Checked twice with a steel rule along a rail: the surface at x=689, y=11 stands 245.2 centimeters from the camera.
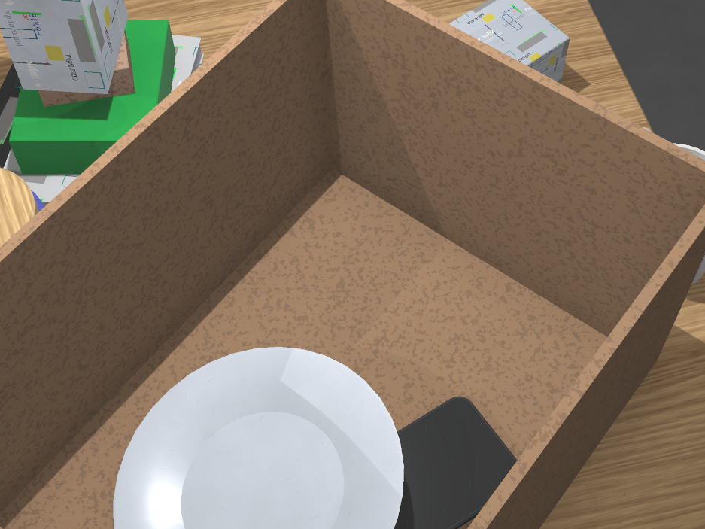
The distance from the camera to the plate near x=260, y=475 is 84.2 centimeters.
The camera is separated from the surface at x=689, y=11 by 245.2 centimeters.
